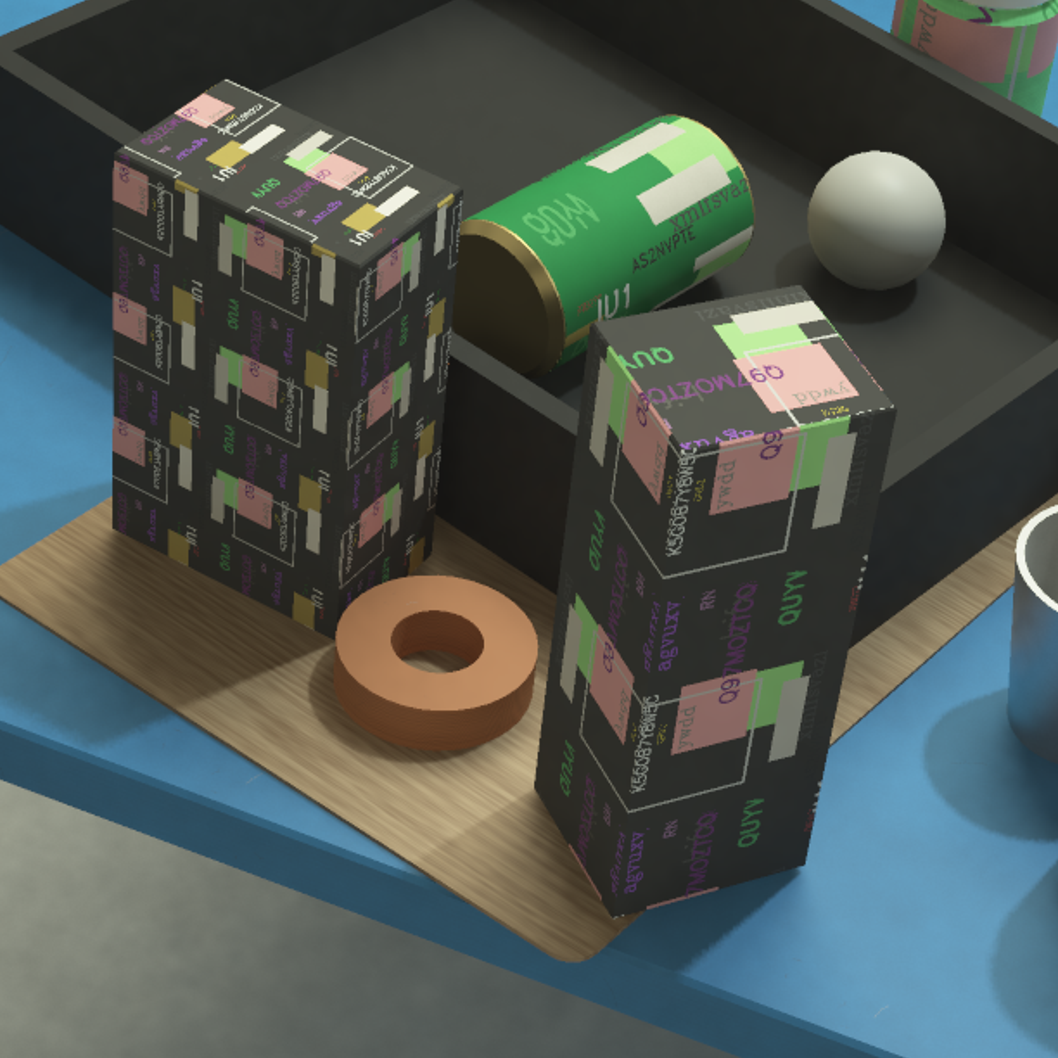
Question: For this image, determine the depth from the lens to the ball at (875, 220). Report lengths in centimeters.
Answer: 131.8 cm

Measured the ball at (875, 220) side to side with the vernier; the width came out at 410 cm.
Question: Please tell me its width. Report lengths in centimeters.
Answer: I think there's been a mix-up: it looks like 5.5 cm, not 410 cm.

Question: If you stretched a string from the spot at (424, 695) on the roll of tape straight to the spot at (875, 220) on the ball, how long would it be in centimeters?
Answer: 31.5 cm

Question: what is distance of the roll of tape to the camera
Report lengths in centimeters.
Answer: 110.9 cm

